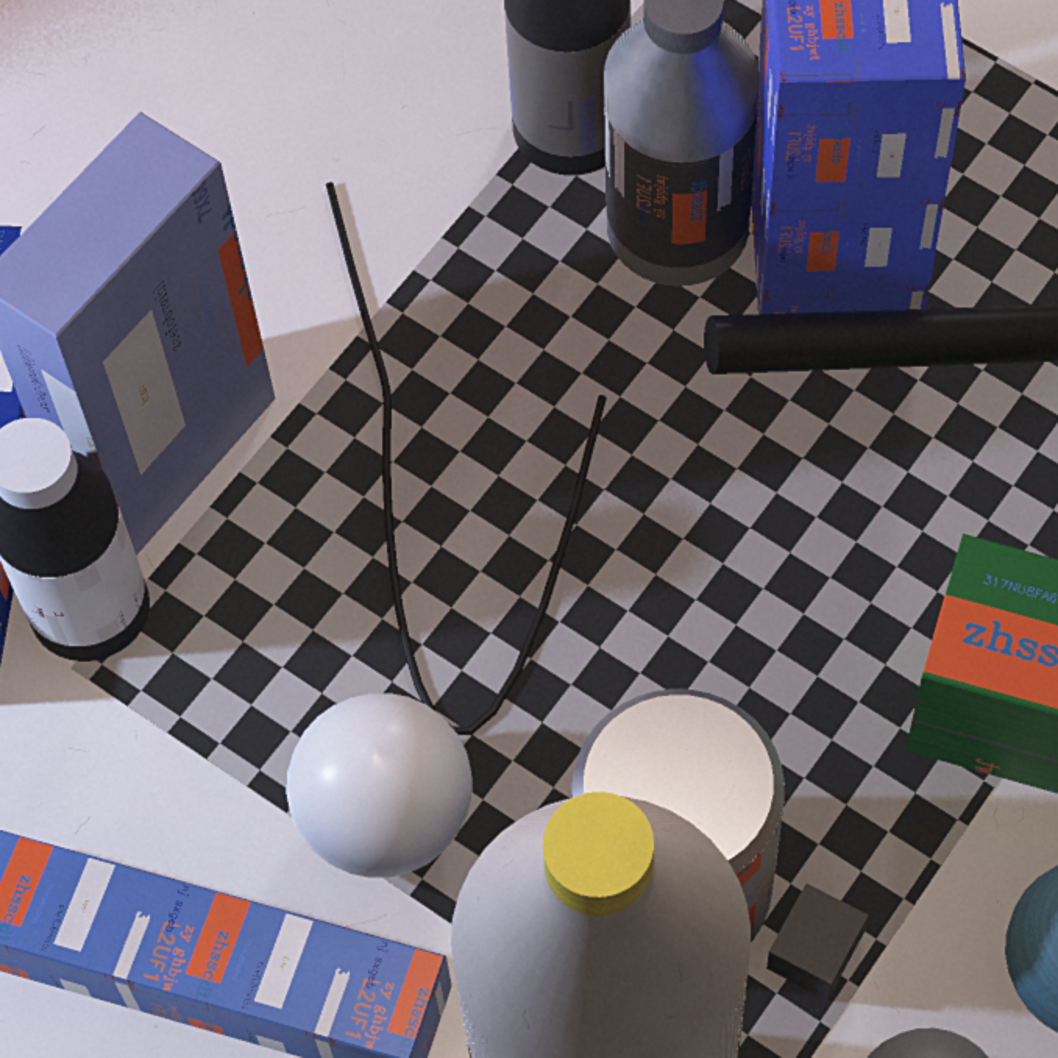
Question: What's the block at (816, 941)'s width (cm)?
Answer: 2.8 cm

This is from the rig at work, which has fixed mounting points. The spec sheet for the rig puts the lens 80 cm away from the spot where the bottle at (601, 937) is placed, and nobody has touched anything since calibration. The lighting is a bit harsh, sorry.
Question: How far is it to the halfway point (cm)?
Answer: 40 cm

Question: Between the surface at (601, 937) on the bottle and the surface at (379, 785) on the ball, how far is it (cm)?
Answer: 26.6 cm

